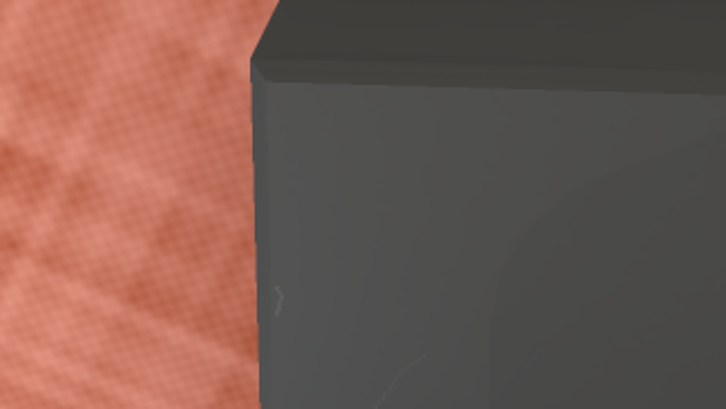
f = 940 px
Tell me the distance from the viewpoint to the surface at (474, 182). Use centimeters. around 6.5 cm
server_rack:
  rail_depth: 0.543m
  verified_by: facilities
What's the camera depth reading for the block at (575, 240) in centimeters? around 6.6 cm
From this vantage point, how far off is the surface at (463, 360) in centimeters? around 7.1 cm
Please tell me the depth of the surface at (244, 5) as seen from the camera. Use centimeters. around 9.9 cm
